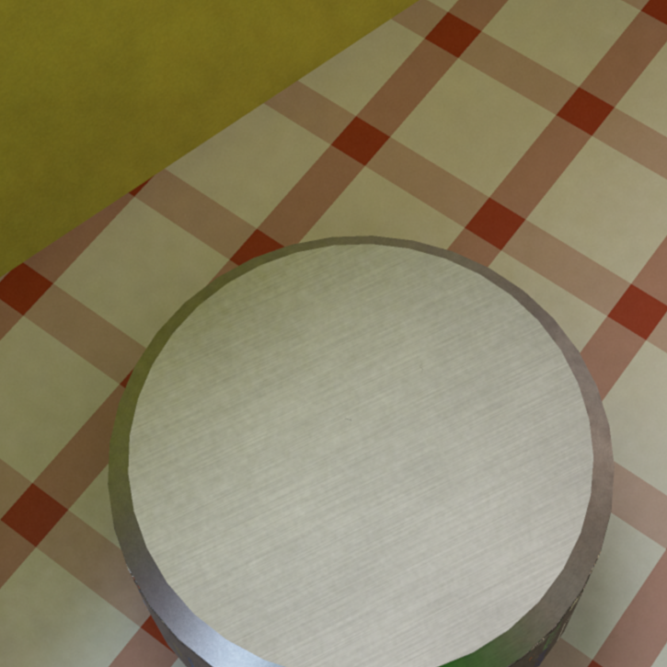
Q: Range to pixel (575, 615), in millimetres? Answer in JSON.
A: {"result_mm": 270}
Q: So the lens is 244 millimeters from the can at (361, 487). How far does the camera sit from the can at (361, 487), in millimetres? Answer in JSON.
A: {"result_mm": 244}
